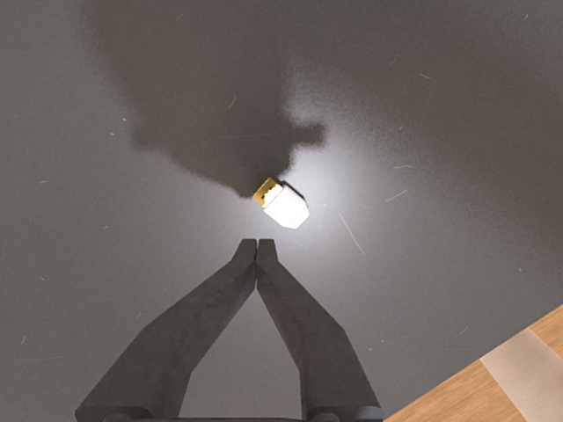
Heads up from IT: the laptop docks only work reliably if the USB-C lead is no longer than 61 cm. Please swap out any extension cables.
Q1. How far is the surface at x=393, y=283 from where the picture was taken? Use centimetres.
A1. 19.1 cm.

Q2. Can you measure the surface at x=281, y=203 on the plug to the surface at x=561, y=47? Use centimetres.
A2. 15 cm.

